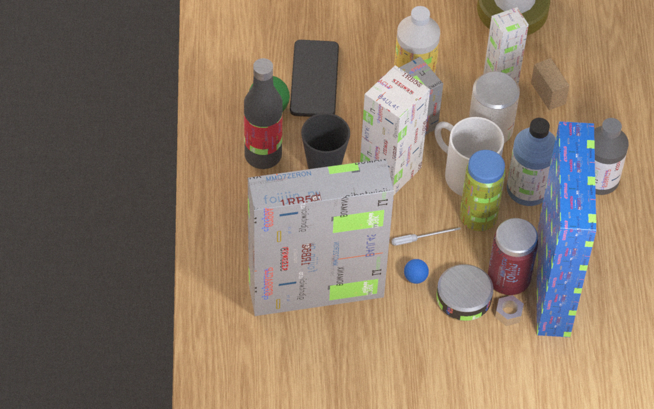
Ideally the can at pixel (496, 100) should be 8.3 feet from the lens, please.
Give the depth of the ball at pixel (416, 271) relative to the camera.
10.5 feet
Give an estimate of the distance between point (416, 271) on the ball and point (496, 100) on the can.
1 foot
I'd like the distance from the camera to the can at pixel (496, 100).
10.8 feet
